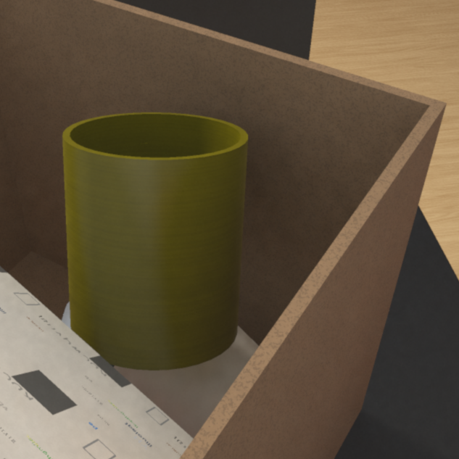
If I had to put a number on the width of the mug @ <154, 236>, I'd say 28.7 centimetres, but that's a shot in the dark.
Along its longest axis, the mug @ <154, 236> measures 12 centimetres.
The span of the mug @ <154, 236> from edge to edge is 7.5 centimetres.
